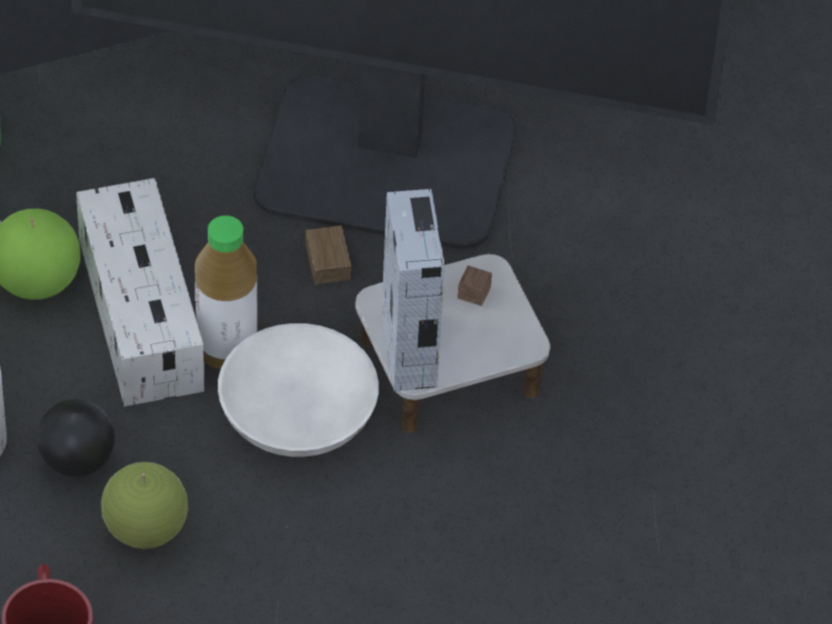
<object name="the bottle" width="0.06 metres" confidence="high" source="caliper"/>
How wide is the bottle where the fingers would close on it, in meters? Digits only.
0.06
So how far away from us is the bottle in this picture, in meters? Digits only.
3.64
